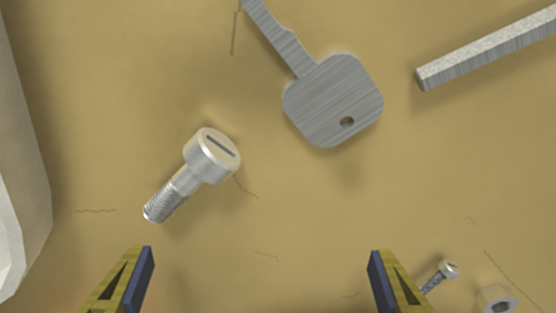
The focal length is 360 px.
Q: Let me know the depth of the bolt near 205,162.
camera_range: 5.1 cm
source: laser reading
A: 5.1 cm
